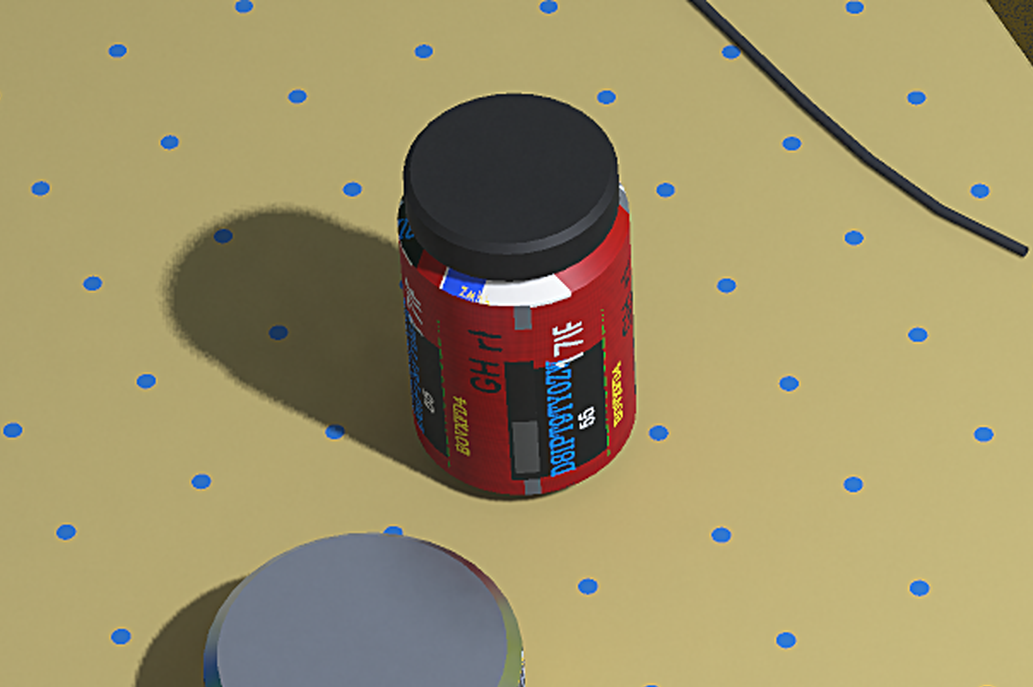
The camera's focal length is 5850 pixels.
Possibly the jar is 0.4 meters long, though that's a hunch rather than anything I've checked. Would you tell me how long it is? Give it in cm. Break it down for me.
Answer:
Depth ≈ 159.1 cm
Opposite edges: (503, 95), (534, 492)
Size in pixels = √((534 - 503)² + (492 - 95)²) = 398 px
Actual size = depth · size in pixels / focal length = 159.1 · 398 / 5850 = 10.8 cm
